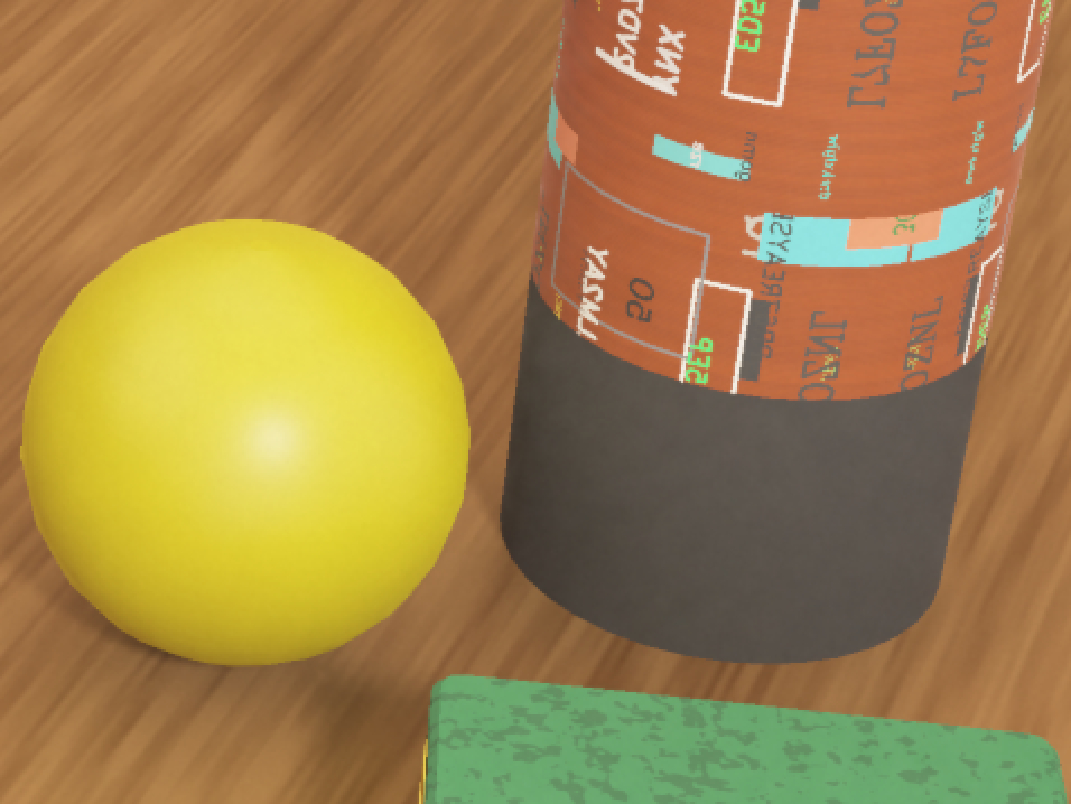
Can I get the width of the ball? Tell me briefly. The true width of the ball is 2.2 inches.
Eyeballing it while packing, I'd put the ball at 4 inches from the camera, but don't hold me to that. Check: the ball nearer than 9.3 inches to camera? nope
